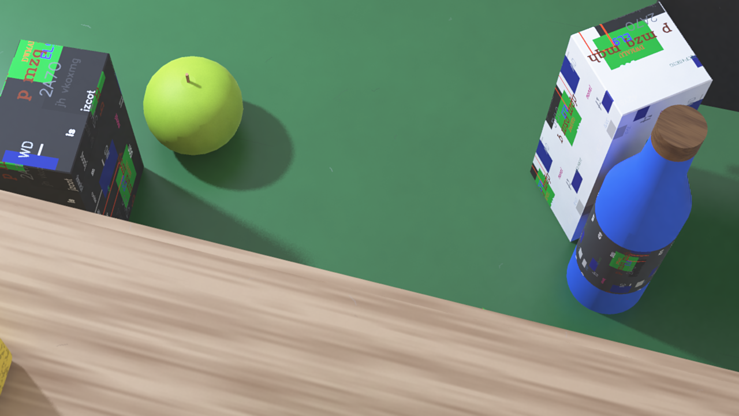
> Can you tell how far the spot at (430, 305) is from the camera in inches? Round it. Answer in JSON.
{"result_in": 15}
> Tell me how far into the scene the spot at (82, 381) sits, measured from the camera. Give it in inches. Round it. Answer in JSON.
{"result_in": 14}
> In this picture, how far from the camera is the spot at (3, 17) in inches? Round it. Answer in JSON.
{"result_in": 40}
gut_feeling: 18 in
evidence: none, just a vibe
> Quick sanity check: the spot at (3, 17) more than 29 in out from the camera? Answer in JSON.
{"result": true}
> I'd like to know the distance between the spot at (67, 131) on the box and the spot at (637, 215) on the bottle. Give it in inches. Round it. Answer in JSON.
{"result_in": 15}
